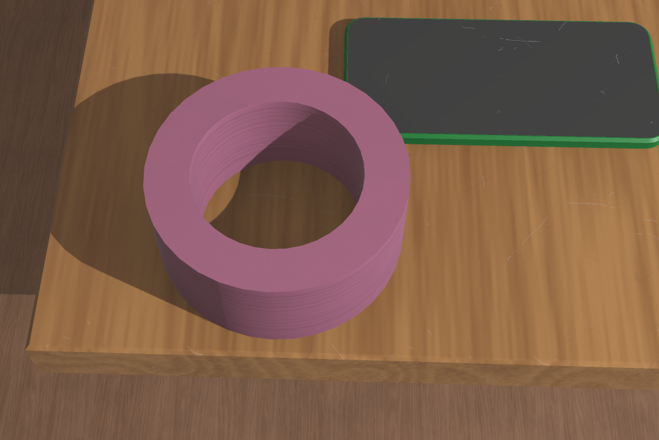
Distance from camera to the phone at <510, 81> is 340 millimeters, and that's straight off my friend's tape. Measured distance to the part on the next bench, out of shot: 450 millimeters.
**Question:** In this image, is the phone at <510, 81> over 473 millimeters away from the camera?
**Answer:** no

